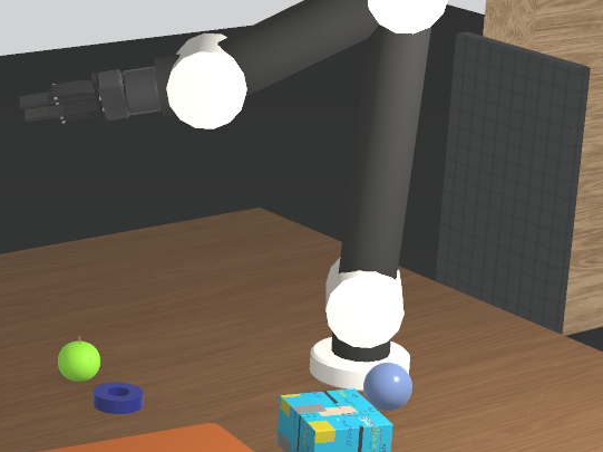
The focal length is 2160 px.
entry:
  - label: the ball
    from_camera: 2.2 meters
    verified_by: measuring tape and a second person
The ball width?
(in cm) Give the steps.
Distance ≈ 220.0 cm (given)
Edge pixels: (363, 386), (411, 386)
Size in pixels = 411 - 363 = 48 px
Real size = distance * size in pixels / focal length = 220.0 * 48 / 2160 = 4.9 cm
